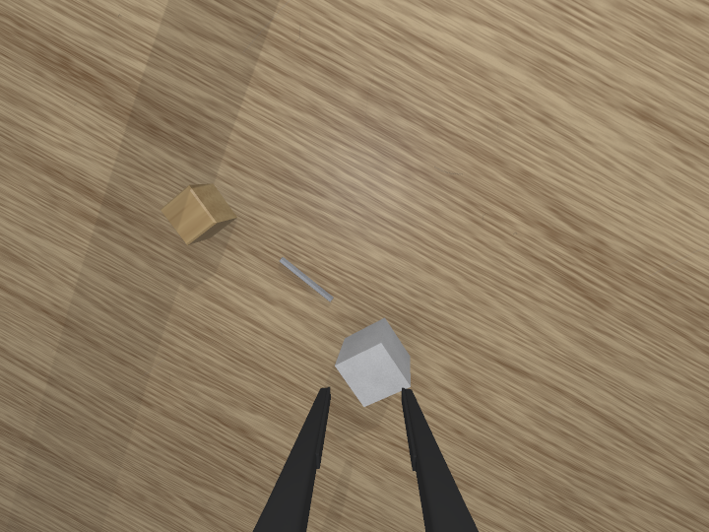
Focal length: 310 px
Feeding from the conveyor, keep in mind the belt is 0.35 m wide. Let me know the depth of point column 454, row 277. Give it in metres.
Relative to the camera, point column 454, row 277 sits at a depth of 0.191 m.
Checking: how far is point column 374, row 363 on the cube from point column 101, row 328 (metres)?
As the crow flies, point column 374, row 363 on the cube to point column 101, row 328 is 0.22 m.
